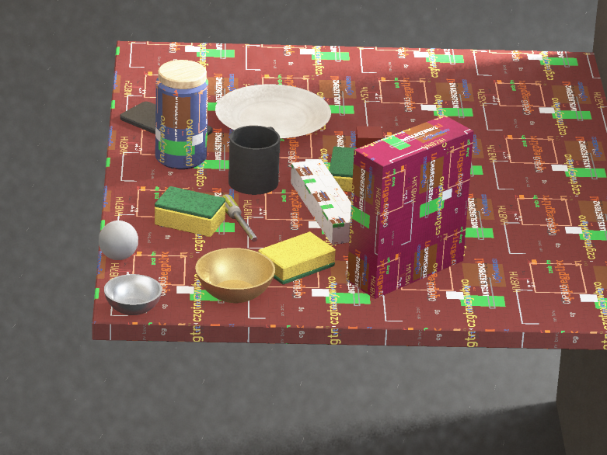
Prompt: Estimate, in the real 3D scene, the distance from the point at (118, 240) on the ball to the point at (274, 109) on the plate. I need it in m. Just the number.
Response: 0.54

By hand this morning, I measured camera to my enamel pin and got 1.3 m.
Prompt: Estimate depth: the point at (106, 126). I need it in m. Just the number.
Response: 5.59

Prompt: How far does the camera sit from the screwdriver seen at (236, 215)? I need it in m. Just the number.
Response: 3.83

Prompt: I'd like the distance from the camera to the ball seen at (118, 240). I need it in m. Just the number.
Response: 3.7

